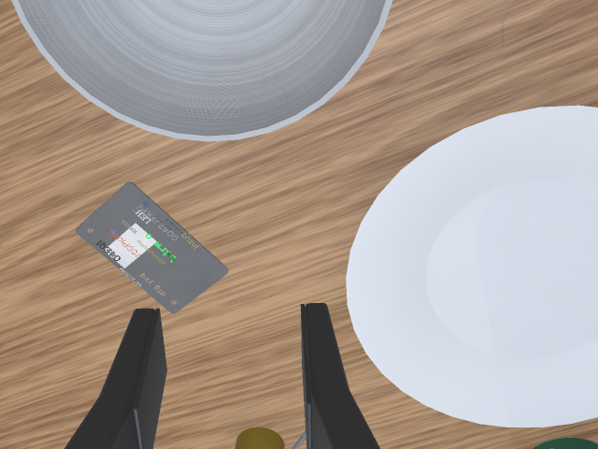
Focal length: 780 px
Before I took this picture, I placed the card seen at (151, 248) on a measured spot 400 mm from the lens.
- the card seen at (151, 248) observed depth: 400 mm.
